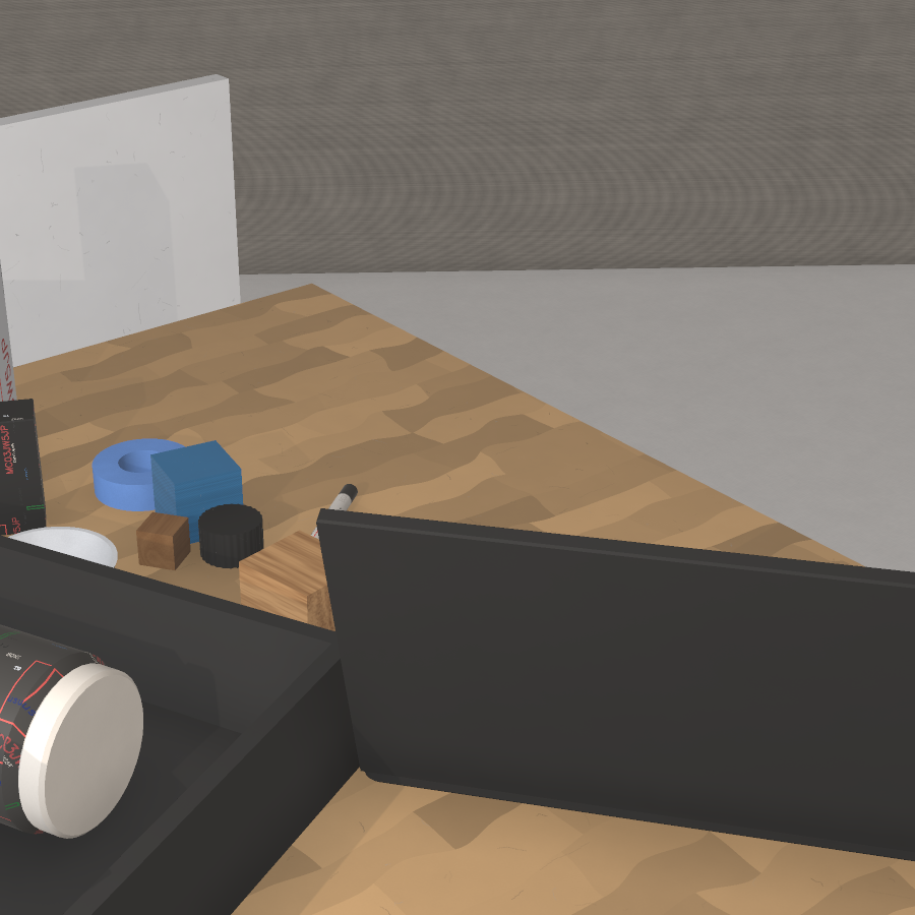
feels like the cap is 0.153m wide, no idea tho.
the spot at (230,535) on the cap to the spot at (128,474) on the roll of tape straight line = 0.113m
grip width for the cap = 0.038m
